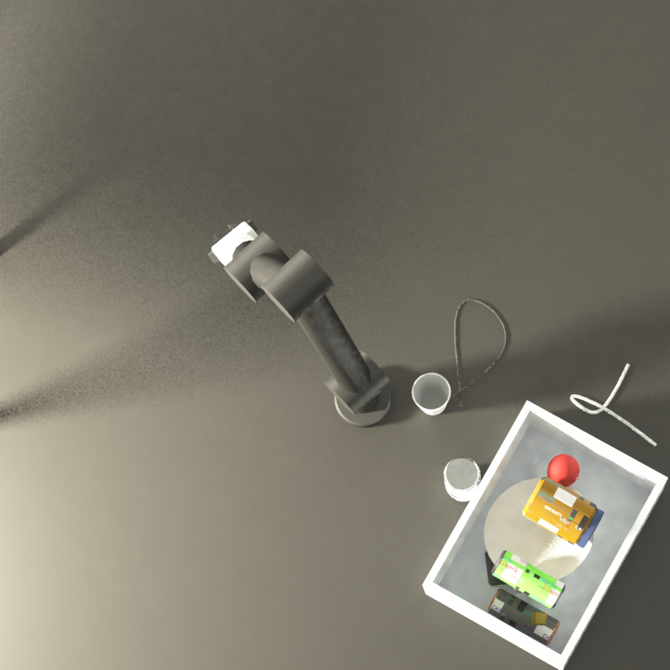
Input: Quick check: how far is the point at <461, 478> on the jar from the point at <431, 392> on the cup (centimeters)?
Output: 24
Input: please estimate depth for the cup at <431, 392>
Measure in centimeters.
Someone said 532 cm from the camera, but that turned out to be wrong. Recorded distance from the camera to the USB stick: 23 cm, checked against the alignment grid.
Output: 489
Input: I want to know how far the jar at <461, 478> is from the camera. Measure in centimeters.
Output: 472
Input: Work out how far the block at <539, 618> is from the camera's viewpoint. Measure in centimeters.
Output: 471
